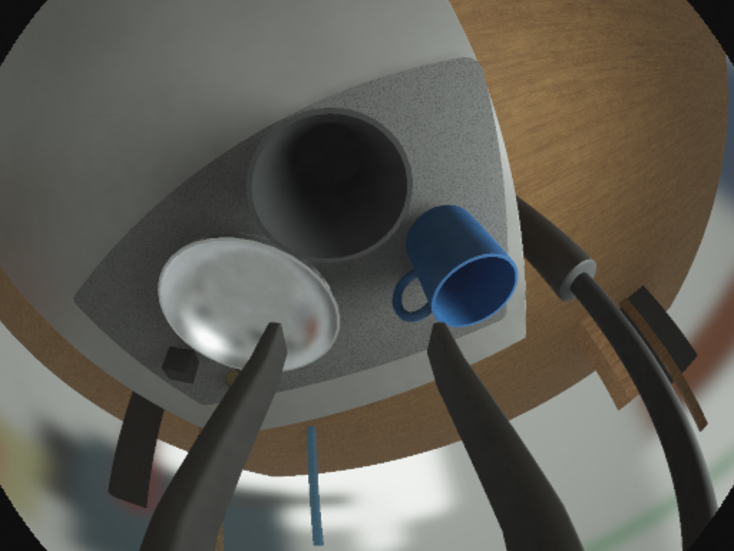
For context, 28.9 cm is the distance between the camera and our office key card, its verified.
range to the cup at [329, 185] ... 21.9 cm
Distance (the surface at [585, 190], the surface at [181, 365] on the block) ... 161.4 cm
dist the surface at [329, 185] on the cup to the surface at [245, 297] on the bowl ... 16.7 cm
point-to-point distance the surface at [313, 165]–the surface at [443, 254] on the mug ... 13.2 cm
